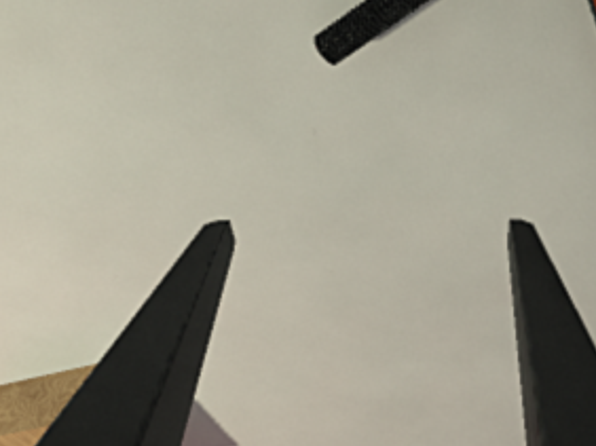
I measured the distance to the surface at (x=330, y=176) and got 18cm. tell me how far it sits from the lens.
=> 18cm
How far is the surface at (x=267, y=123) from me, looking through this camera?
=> approx. 17cm
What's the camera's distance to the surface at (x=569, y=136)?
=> approx. 16cm
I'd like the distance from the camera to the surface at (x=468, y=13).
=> approx. 14cm
